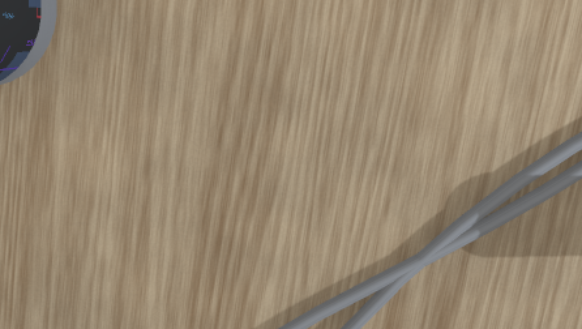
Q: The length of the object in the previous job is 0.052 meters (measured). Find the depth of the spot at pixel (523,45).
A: 0.253 meters
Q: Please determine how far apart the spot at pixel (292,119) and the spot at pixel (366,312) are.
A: 0.074 meters
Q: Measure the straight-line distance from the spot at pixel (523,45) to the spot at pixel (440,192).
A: 0.057 meters
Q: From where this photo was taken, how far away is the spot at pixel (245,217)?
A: 0.267 meters
